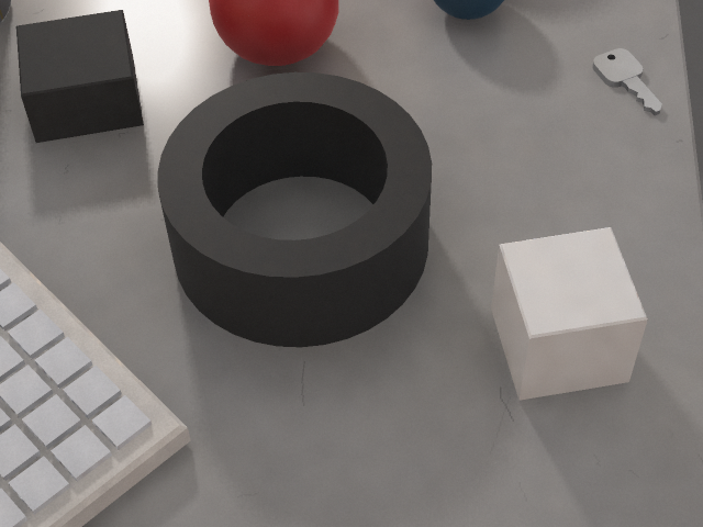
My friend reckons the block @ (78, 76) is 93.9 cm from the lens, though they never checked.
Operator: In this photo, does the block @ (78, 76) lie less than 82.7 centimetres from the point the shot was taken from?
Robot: Yes
